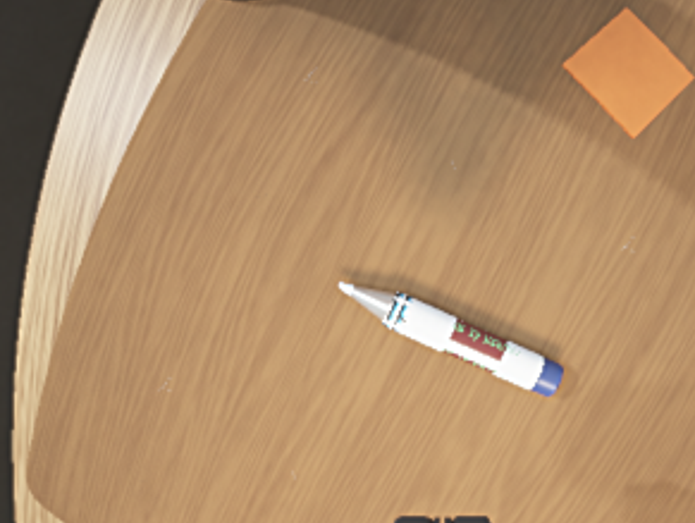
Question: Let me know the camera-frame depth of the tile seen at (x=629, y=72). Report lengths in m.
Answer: 0.226 meters

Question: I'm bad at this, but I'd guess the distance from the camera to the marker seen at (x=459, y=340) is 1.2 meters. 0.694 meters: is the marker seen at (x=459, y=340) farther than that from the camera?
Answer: no

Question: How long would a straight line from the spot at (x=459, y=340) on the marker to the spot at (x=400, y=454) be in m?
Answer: 0.07 meters

